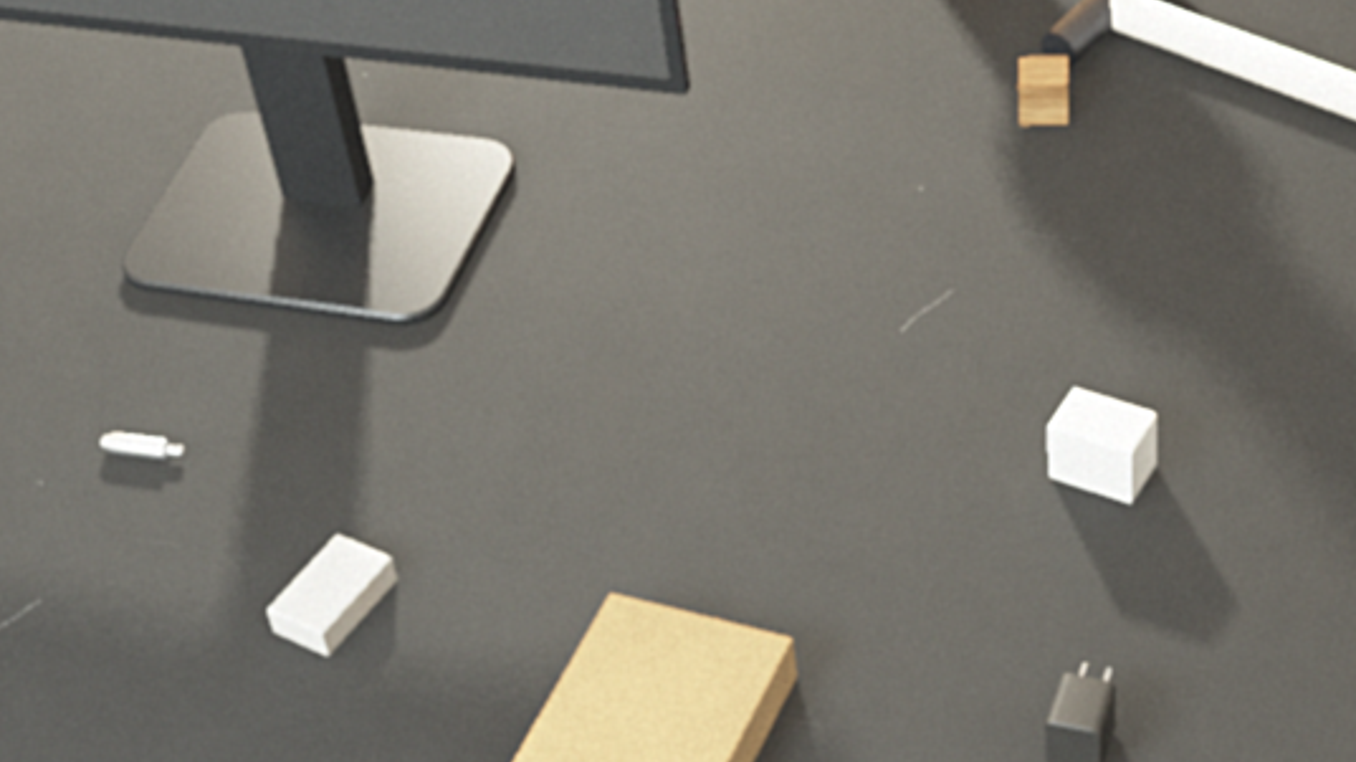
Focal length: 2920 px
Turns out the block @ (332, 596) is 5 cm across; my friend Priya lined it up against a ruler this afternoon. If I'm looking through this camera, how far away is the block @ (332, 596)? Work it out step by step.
True span = 5.0 cm (your figure)
Edges: (307, 570), (361, 620)
Apparent span = sqrt((361 - 307)^2 + (620 - 570)^2) = 74 px
Distance from the camera = focal length * true span / apparent span = 2920 * 5.0 / 74 = 197.3 cm
